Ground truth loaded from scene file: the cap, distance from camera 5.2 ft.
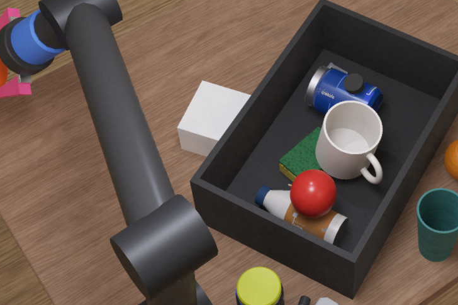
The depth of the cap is 5.2 ft.
